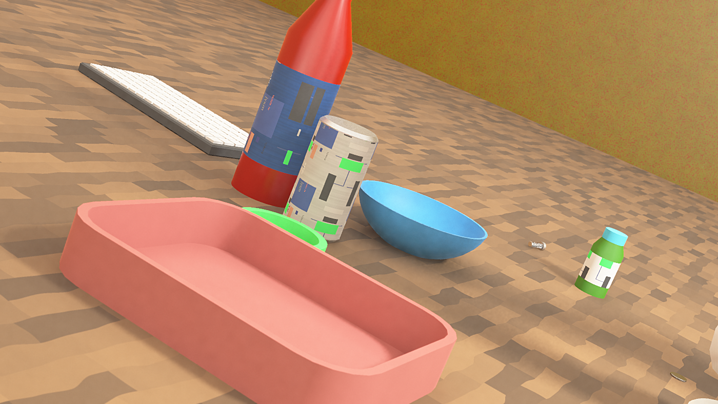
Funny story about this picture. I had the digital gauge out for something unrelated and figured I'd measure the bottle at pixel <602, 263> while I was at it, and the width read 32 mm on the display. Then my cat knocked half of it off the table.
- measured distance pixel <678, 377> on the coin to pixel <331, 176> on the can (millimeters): 330
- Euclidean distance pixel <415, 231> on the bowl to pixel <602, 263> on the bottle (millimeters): 243
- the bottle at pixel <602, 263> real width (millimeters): 32
